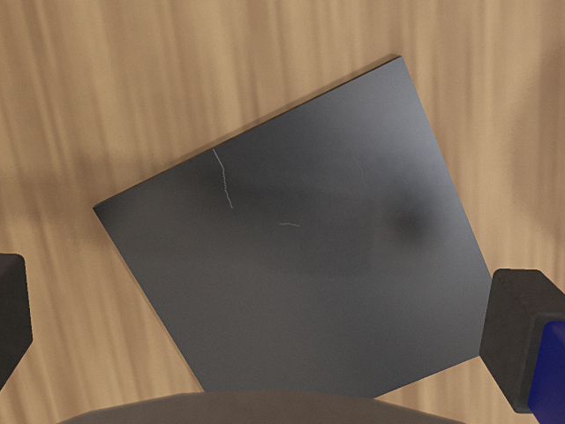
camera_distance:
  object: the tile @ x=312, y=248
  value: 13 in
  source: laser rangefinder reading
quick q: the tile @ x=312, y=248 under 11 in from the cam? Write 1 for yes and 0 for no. 0
